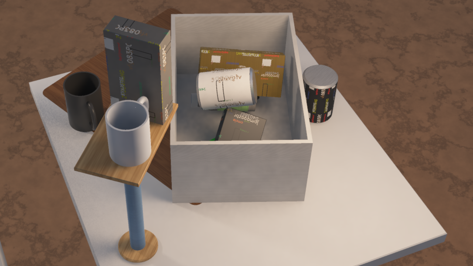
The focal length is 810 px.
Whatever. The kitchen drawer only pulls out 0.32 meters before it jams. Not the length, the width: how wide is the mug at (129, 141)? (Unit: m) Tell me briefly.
The physical width of the mug at (129, 141) comes out to 0.06 meters.
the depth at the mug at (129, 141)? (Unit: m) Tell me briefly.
Along the camera's viewing axis, the mug at (129, 141) is 1.21 meters out.
